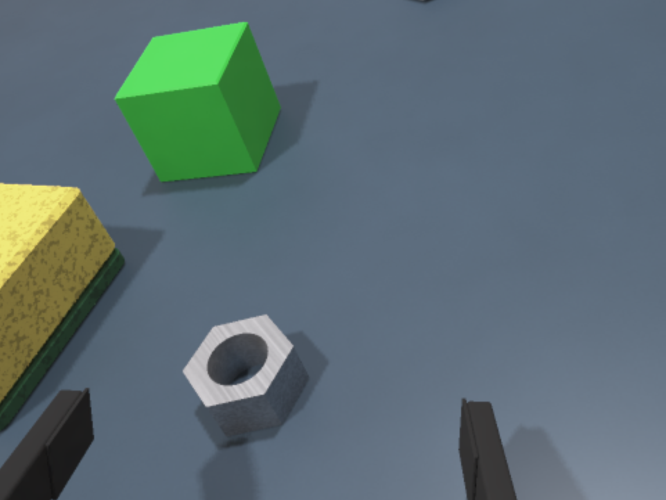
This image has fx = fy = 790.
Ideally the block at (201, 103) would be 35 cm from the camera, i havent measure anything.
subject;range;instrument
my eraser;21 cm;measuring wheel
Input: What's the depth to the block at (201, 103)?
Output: 26 cm
